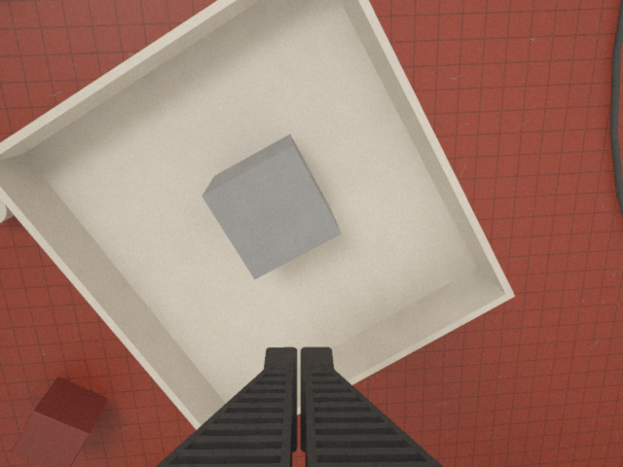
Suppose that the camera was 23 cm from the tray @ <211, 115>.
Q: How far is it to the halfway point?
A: It works out to 11.5 cm.
